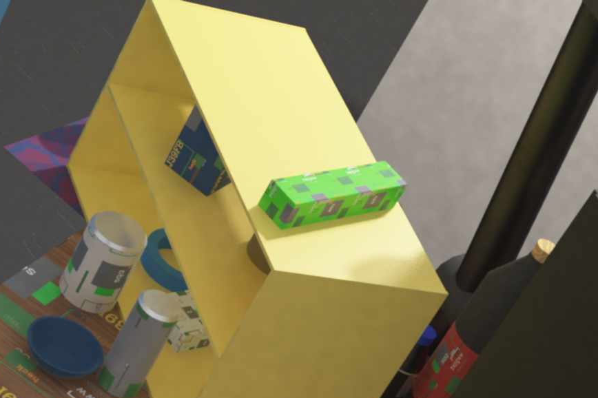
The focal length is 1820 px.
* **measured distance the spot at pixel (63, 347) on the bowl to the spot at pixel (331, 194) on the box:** 1.2 feet
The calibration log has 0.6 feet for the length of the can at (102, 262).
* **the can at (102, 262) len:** 0.6 feet
